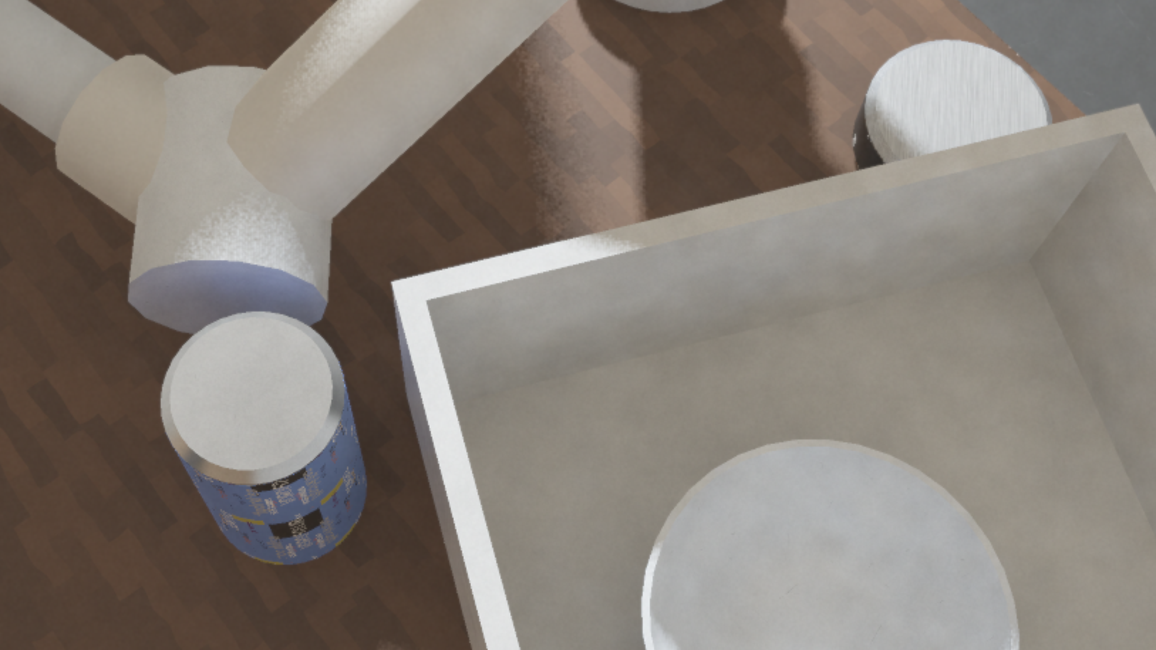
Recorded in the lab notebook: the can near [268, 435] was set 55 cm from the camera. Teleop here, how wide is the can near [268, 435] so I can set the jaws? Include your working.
Depth = 55.0 cm (your figure)
Edges: (193, 480), (346, 395)
Apparent size = √((346 − 193)² + (480 − 395)²) = 175 px
Focal length ≈ 1550 px
Actual size = depth × apparent size / focal length = 55.0 × 175 / 1550 = 6.2 cm
